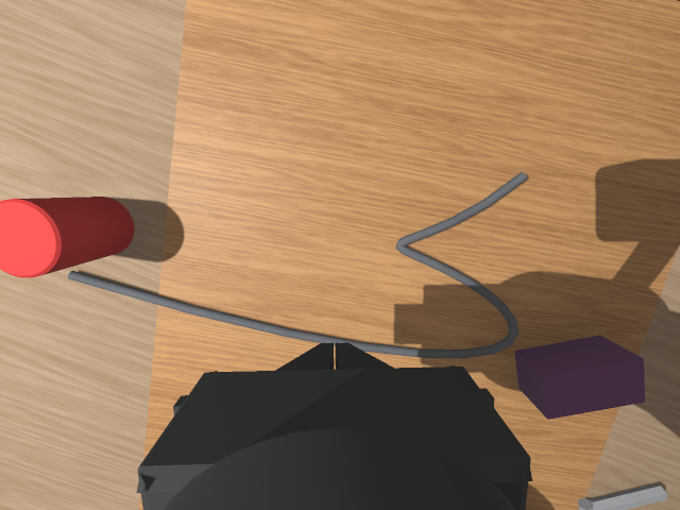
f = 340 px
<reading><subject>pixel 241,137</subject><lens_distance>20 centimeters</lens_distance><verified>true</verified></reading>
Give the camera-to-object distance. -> 20 centimeters
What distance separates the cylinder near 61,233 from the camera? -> roughly 15.3 centimeters
